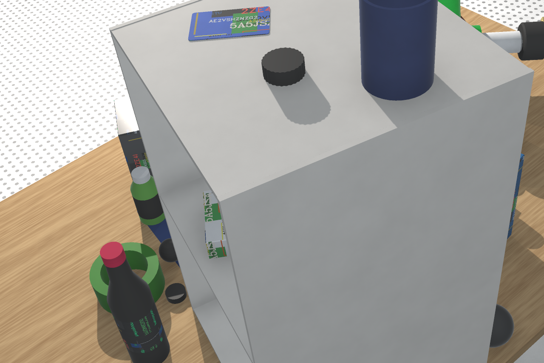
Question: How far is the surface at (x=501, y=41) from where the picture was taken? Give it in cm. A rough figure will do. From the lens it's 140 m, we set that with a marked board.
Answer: It looks closer to 144 cm, so I'd double-check that 140 m.

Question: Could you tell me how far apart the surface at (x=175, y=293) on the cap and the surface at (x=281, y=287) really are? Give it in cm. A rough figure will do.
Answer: Looks like 50 cm.

